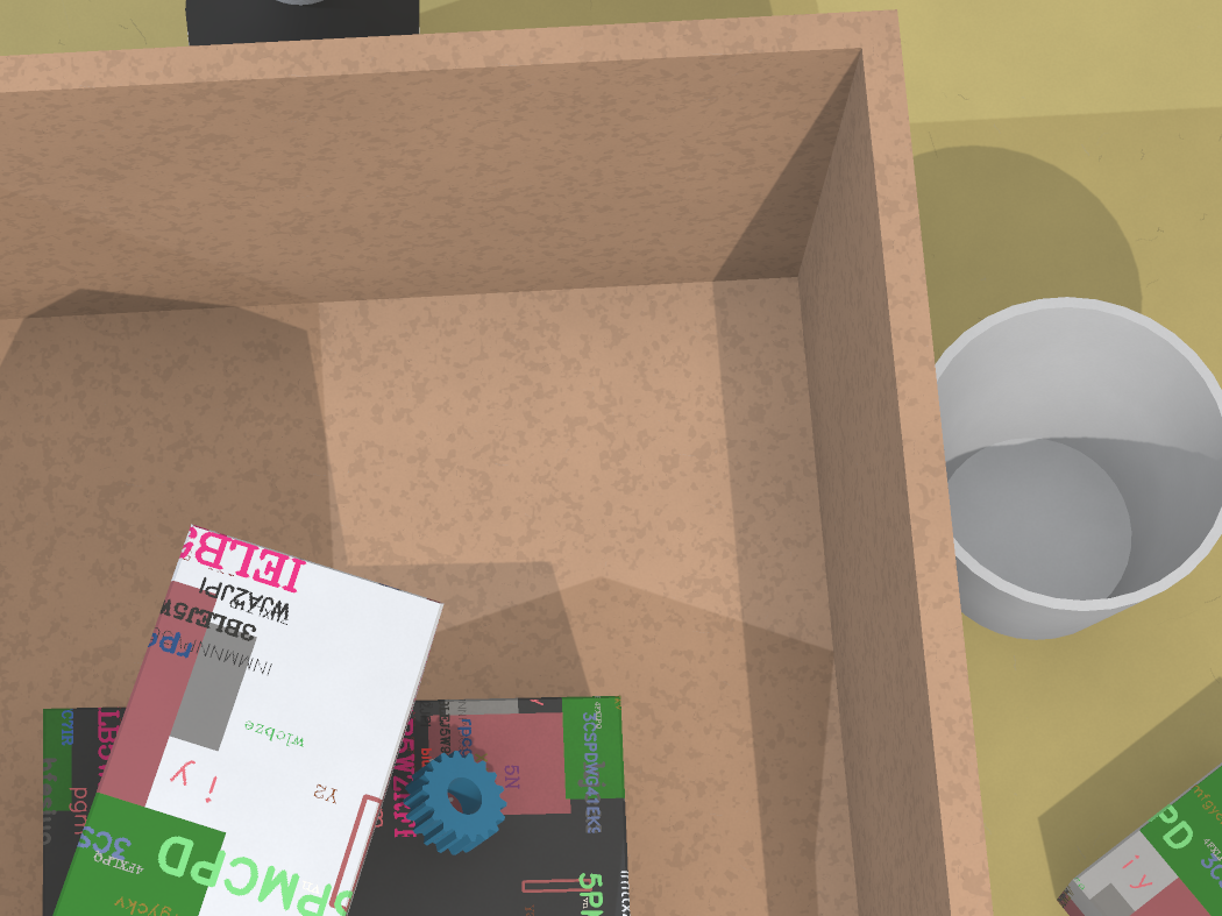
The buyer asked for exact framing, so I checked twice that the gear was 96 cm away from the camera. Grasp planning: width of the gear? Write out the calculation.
Depth = 96.0 cm (your figure)
Endpoints: (414, 832), (495, 773)
Span in pixels = √((495 - 414)² + (832 - 773)²) = 100 px
Focal length ≈ 4020 px
Physical span = depth × span in pixels / focal length = 96.0 × 100 / 4020 = 2.4 cm
